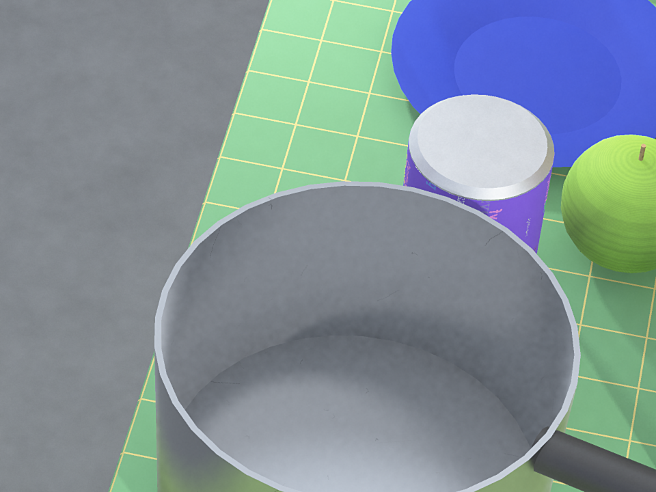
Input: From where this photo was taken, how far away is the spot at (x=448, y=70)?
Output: roughly 1.52 meters
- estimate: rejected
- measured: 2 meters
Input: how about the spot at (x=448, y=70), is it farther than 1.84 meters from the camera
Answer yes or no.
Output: yes
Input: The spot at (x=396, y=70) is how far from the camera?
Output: roughly 1.98 meters
